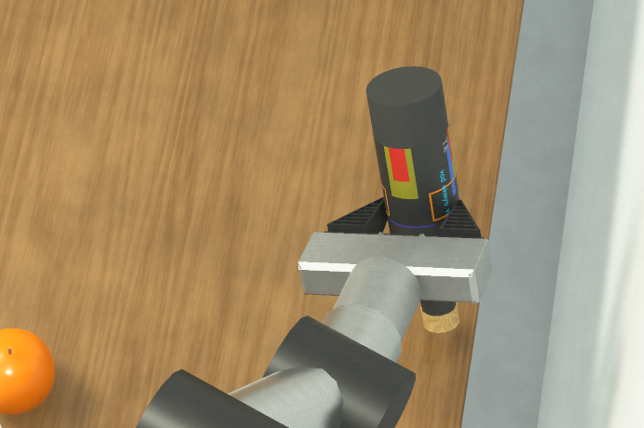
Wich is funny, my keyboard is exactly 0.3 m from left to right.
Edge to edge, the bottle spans 0.06 m.
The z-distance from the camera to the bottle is 2.06 m.
